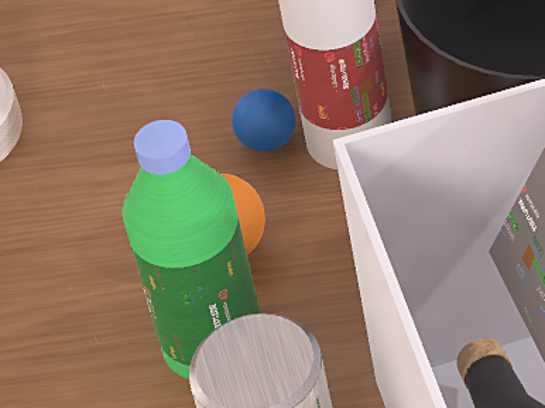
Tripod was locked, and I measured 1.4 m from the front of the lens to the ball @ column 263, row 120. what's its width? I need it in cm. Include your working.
Distance from the camera = 140.0 cm (your figure)
Opposite edges: (232, 120), (294, 120)
Span in pixels = 294 - 232 = 62 px
Focal length ~ 2100 px
True span = distance from the camera * span in pixels / focal length = 140.0 * 62 / 2100 = 4.1 cm
